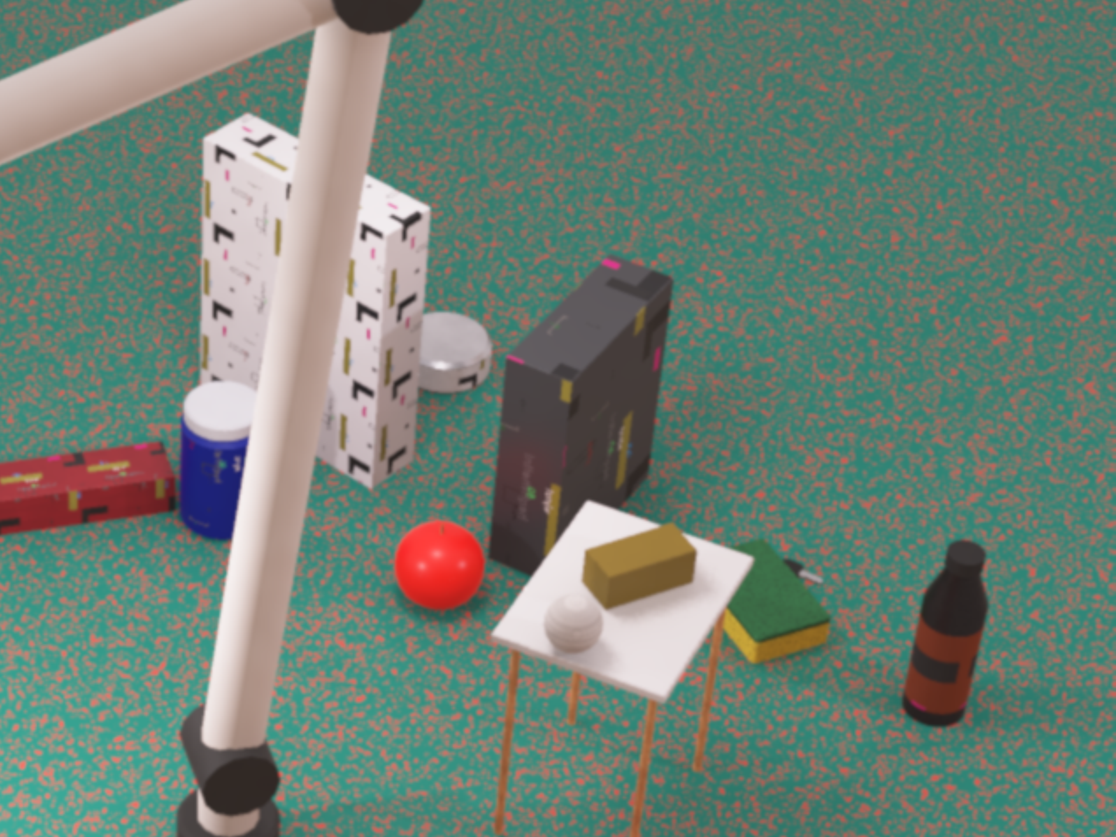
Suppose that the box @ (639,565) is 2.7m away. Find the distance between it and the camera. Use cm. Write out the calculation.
Depth = 270.0 cm (from the question)
No estimate is needed, so the answer is 270.0 cm.
